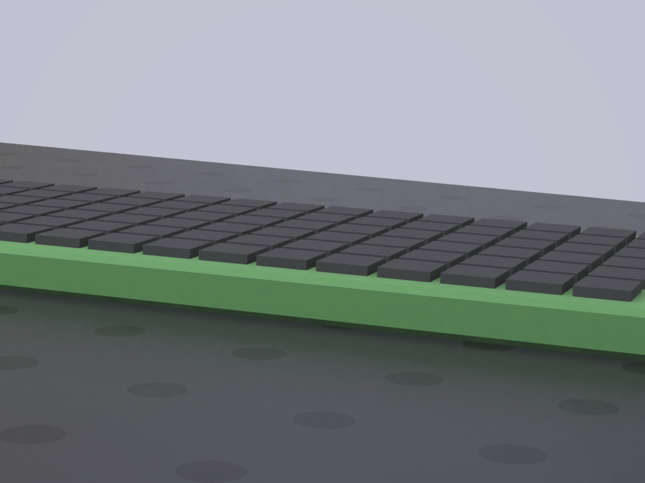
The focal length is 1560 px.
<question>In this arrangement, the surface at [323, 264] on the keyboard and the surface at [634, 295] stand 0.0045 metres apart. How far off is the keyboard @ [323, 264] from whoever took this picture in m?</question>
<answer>0.456 metres</answer>
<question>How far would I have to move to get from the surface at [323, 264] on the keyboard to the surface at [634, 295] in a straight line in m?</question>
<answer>Roughly 0.09 metres. The 0.0045 metres figure must have the wrong number or unit.</answer>
